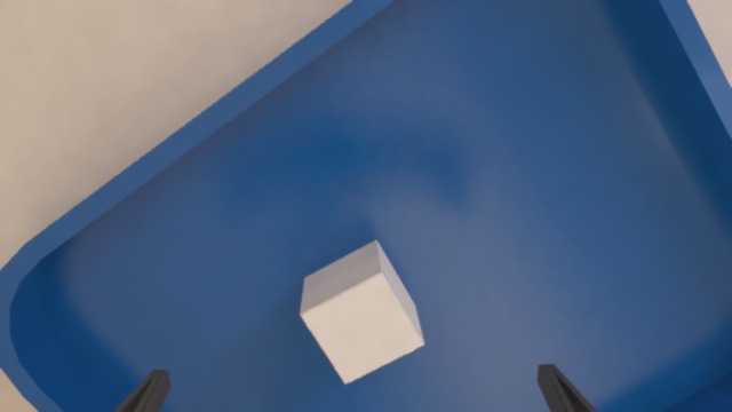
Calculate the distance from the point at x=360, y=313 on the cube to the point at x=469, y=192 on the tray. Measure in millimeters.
It's about 59mm.
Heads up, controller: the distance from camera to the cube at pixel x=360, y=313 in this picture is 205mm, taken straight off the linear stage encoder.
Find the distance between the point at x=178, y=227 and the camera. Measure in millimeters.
That's 226mm.
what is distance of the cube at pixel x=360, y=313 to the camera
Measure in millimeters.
205mm, going by the figure you gave.
